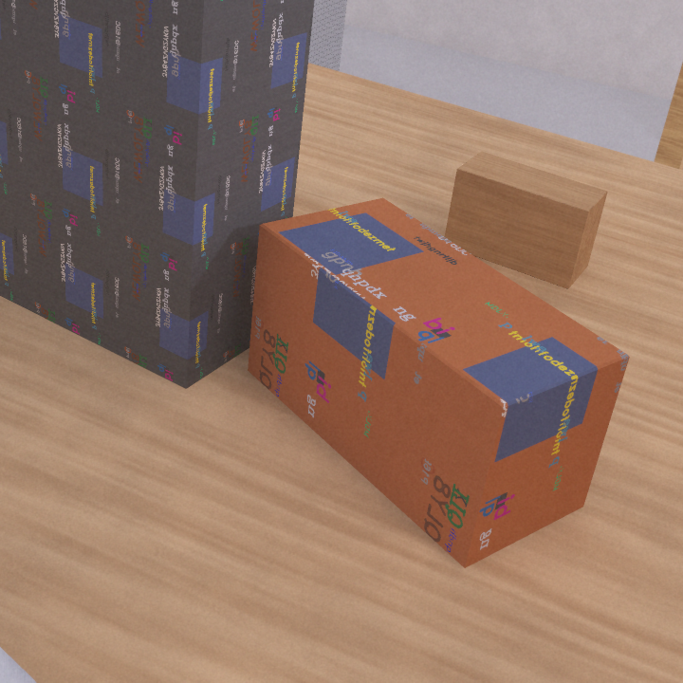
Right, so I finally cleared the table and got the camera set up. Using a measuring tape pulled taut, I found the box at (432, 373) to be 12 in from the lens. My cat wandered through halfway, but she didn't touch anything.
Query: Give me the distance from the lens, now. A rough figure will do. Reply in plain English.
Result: From what you told me, 12 in.
